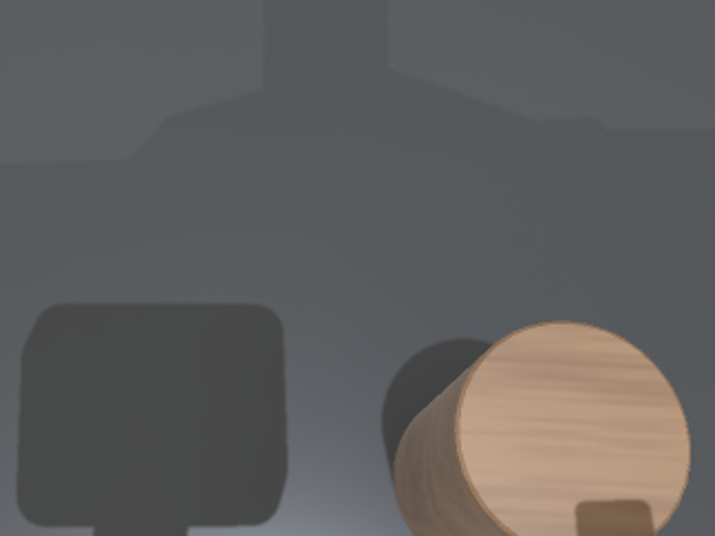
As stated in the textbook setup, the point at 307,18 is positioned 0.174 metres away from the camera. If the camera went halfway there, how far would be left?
0.087 metres
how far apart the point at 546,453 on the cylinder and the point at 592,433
0.005 metres
